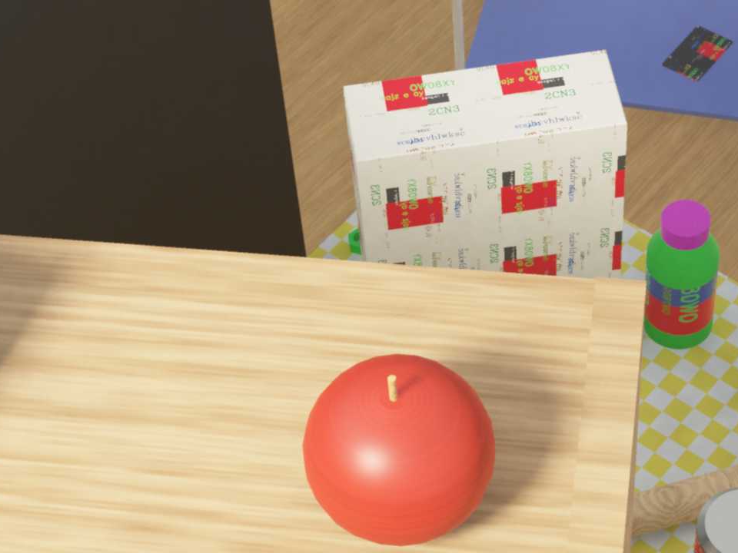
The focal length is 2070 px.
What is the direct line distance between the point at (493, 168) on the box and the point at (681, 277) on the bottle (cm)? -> ~16.3 centimeters
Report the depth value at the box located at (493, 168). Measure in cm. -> ~118.8 centimeters
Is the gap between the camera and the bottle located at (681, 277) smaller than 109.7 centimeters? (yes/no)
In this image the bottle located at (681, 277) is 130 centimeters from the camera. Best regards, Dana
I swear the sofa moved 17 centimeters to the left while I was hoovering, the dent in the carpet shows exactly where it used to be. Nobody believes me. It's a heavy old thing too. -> No
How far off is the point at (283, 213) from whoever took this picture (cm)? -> ~175.1 centimeters
